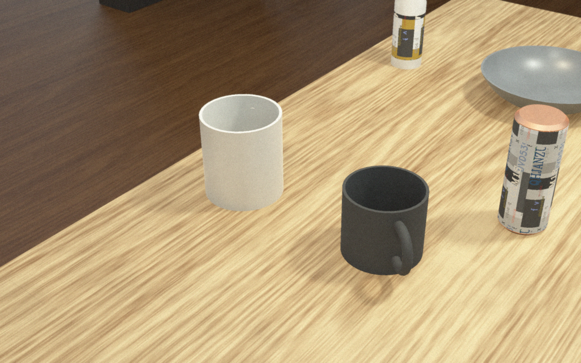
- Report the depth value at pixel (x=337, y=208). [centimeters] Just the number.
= 86.8
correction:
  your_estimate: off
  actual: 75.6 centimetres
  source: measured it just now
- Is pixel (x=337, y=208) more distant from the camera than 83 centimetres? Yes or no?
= No.
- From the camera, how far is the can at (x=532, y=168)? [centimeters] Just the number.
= 67.3
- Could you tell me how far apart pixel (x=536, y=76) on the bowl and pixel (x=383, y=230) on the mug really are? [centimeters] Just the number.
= 45.4
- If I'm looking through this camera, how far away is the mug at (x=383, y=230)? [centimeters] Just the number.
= 64.3
